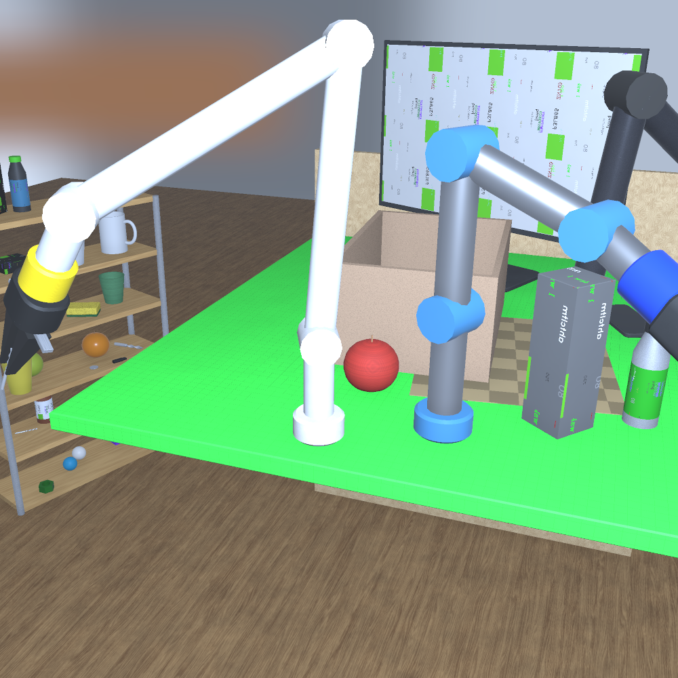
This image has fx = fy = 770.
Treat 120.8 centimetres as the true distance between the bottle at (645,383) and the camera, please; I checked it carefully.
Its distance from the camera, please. 120.8 centimetres
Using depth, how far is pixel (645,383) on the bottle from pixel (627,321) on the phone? around 49.1 centimetres
